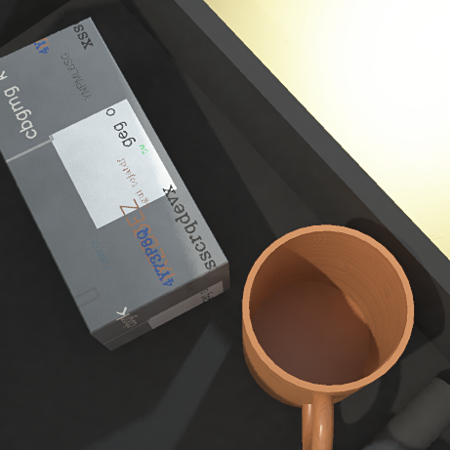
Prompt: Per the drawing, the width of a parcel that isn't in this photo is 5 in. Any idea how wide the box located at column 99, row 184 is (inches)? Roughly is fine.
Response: 3

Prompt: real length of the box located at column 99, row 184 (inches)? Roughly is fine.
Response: 7

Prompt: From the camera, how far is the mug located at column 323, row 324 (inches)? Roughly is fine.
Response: 16

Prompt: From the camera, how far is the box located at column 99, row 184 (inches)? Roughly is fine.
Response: 14

